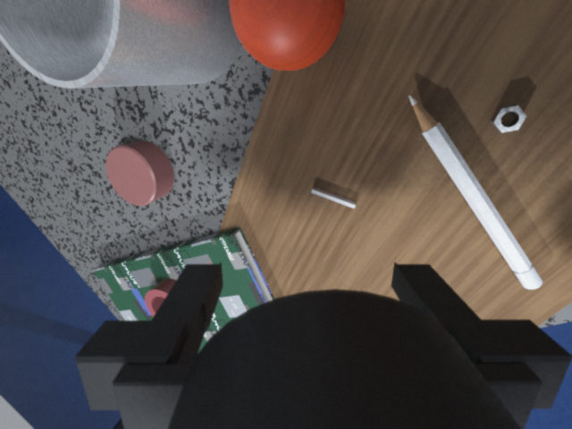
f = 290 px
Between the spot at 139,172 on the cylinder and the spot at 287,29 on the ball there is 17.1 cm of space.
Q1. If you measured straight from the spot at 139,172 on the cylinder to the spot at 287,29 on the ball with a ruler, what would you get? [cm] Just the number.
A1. 17.1

